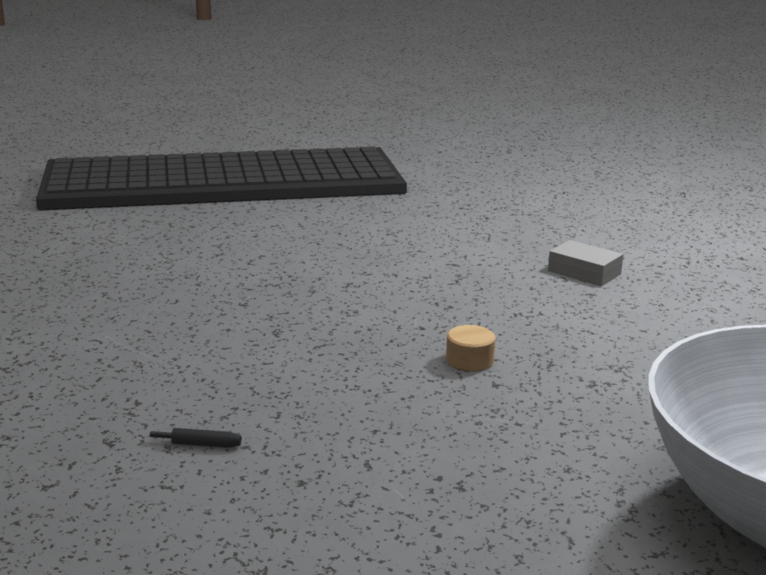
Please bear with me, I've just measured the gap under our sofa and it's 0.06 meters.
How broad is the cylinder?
~0.03 meters
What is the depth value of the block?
~0.86 meters
